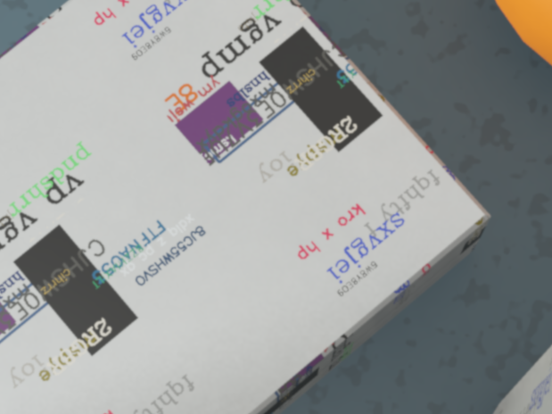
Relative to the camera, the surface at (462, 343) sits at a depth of 34.6 cm.
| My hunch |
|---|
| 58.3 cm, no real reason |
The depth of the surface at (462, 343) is 34.6 cm.
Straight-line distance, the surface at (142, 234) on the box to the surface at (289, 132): 3 cm.
